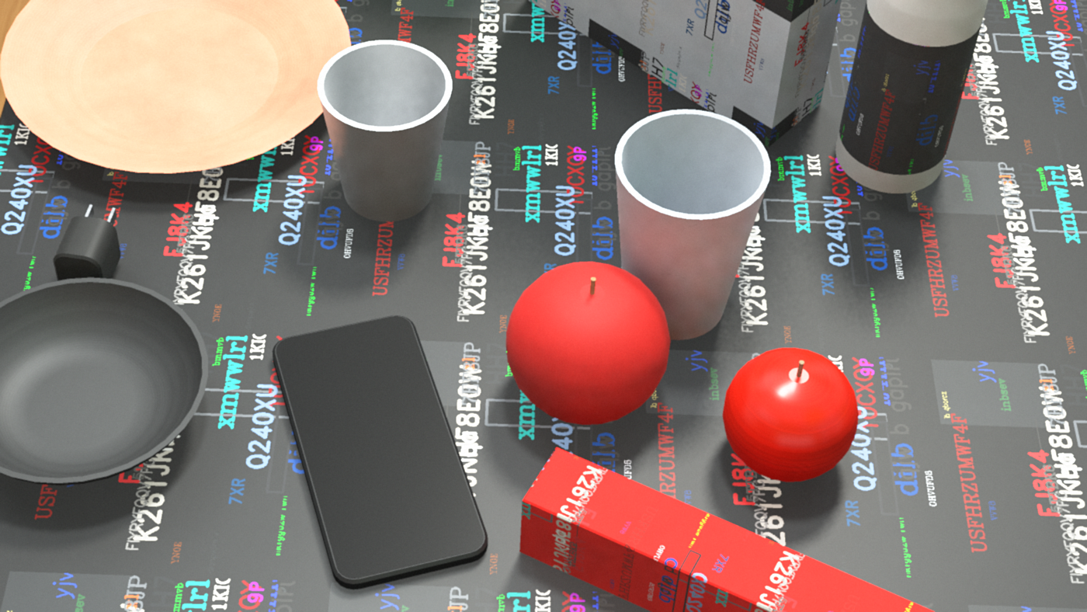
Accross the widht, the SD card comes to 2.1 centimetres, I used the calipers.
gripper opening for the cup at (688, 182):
6.9 centimetres.
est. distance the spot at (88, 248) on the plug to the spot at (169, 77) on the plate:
17 centimetres.
